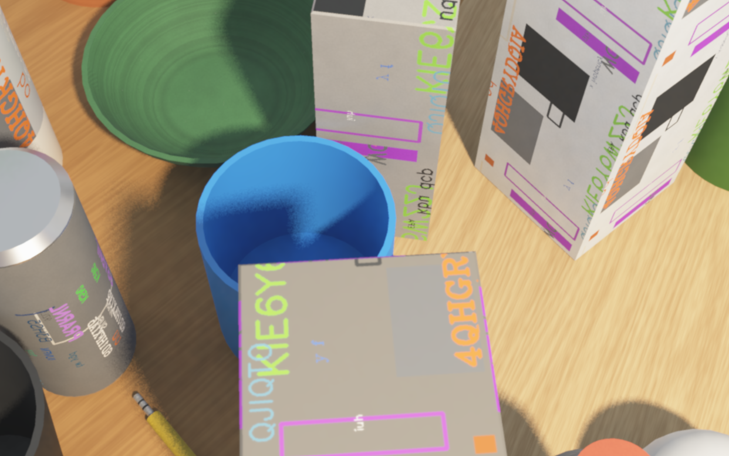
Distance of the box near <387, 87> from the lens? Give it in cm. 40.5 centimeters
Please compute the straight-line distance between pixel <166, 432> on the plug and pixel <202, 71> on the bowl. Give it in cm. 21.5 centimeters
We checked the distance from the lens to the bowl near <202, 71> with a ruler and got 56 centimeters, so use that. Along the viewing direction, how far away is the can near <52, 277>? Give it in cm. 36.9 centimeters
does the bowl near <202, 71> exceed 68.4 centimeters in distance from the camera No
